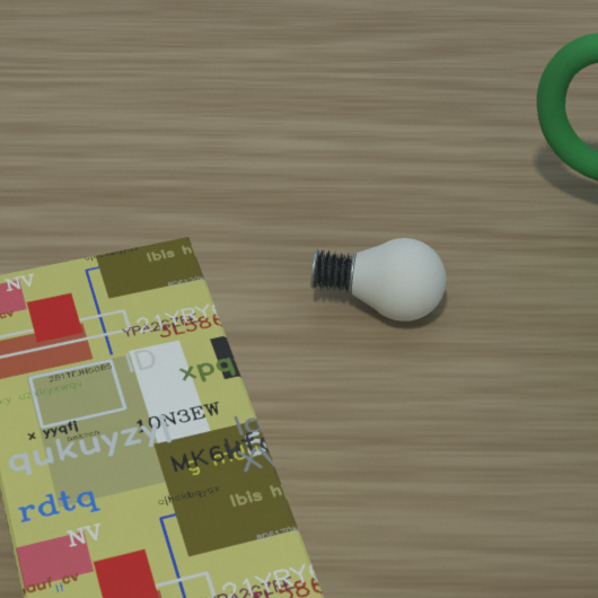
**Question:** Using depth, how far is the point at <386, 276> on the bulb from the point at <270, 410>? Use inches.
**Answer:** 2.3 inches

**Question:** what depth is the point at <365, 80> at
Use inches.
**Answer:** 23.2 inches

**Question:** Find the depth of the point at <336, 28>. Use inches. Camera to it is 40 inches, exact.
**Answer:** 40 inches

